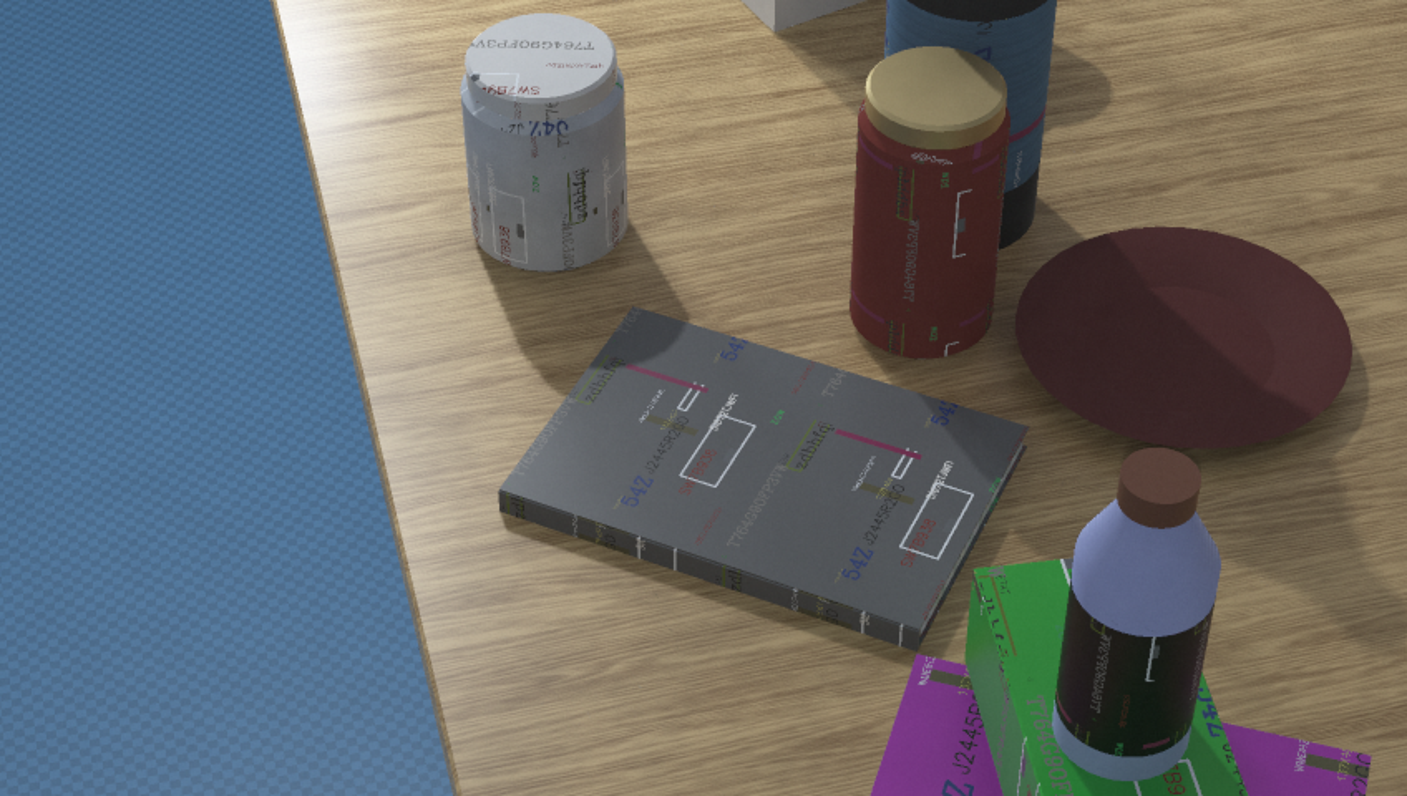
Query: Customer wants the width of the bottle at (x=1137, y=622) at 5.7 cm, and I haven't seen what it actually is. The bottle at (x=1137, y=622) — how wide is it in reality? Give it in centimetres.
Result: Roughly 5.5 cm.
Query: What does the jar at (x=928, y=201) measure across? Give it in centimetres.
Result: Roughly 7.3 cm.
